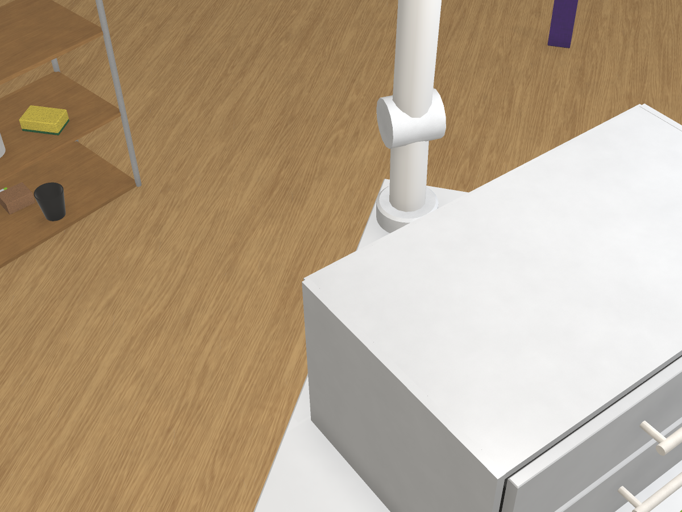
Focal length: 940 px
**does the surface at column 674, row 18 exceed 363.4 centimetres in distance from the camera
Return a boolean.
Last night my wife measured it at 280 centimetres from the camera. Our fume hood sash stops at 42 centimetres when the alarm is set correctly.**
False

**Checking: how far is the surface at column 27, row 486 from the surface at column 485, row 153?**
132.1 centimetres

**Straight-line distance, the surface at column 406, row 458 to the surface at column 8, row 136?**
156.2 centimetres

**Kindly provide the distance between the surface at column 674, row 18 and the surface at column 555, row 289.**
227.8 centimetres

